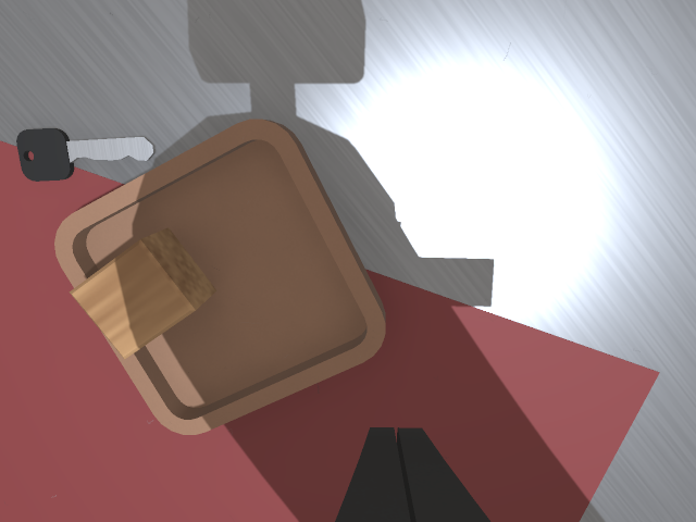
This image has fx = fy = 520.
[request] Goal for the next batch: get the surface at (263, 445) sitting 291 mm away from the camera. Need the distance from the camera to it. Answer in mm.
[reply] 220 mm
